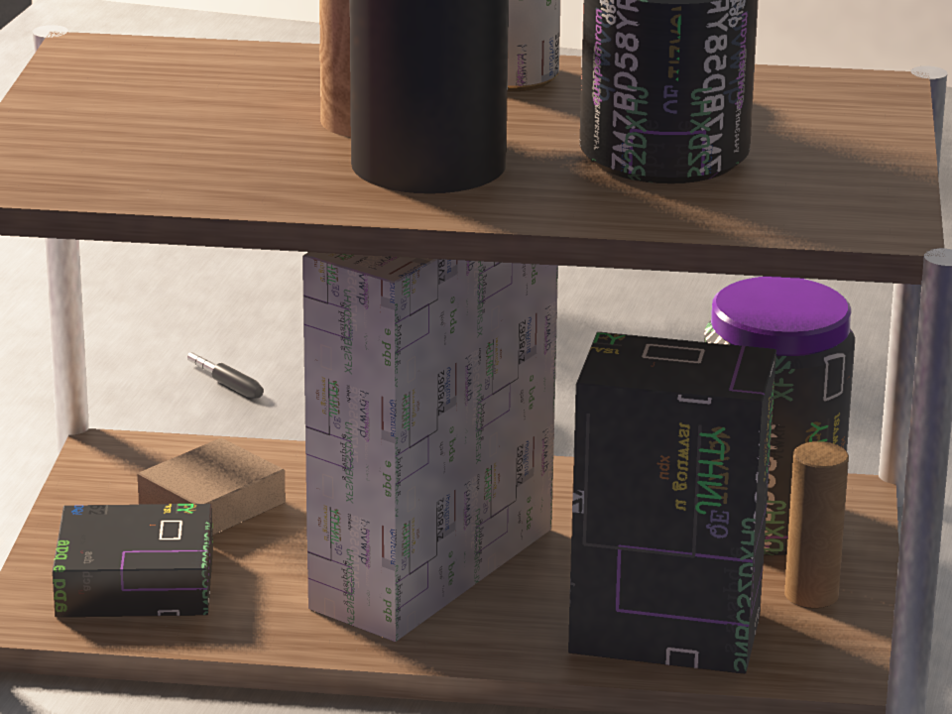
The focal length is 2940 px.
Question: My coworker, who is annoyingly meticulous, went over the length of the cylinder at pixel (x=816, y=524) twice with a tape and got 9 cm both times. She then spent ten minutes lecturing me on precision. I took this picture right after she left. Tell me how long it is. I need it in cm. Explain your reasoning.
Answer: Actual size ~ 9.0 cm (given)
So the length is 9.0 cm.
